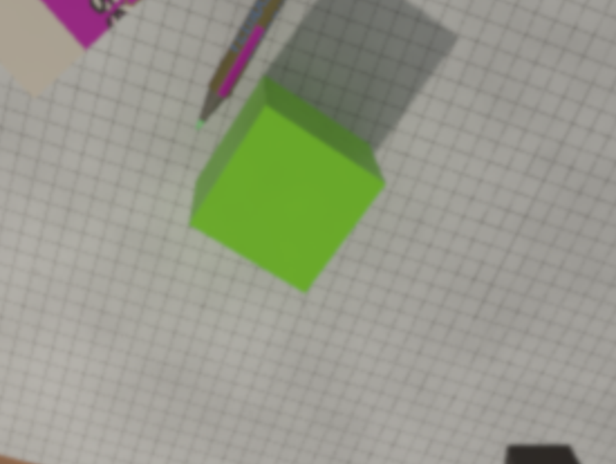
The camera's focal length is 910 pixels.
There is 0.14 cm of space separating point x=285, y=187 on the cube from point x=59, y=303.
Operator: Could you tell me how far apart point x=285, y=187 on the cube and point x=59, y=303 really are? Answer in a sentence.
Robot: About 0.14 m, going by the photo. Is 0.14 cm a typo?
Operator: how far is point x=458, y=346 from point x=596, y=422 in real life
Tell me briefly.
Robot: 0.09 m or so.
